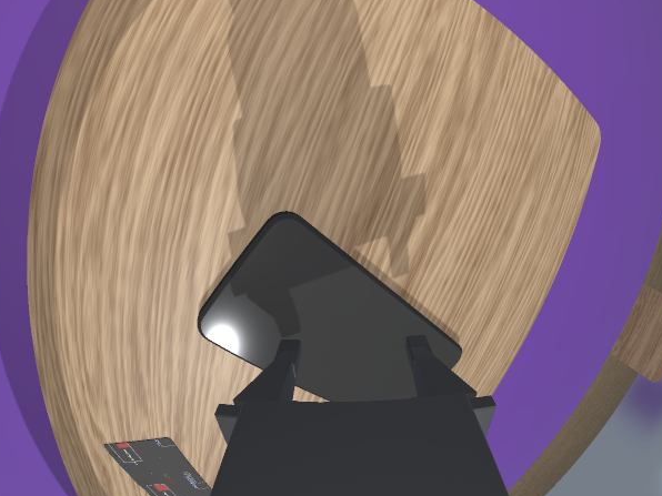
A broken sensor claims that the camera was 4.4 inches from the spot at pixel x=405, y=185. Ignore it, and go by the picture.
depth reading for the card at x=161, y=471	6.2 inches
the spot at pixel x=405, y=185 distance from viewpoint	5.7 inches
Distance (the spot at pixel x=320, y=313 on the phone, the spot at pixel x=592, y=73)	10.2 inches
